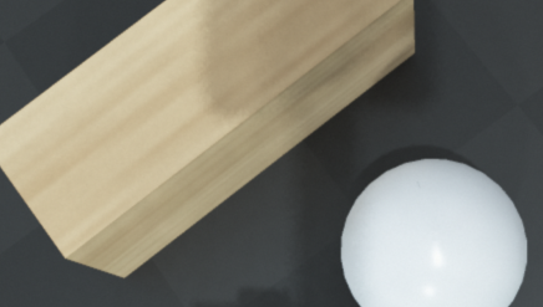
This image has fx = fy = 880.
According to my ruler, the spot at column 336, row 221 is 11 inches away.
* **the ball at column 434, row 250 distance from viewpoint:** 8.7 inches
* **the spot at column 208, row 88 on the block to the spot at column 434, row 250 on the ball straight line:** 3 inches
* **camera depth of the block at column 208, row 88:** 9.7 inches
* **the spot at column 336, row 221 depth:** 11 inches
